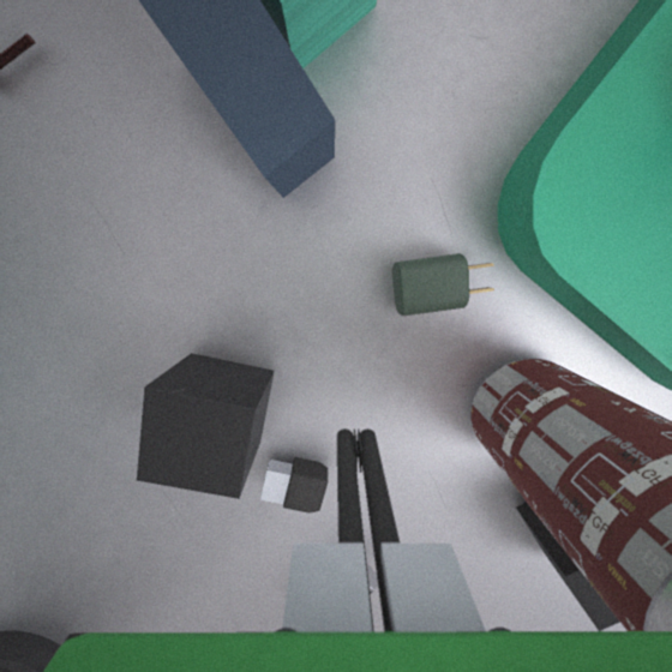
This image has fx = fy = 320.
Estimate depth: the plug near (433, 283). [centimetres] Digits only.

15.9

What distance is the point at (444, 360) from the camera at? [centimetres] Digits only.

19.2

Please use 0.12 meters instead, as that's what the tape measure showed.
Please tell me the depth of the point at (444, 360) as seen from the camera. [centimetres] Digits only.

12

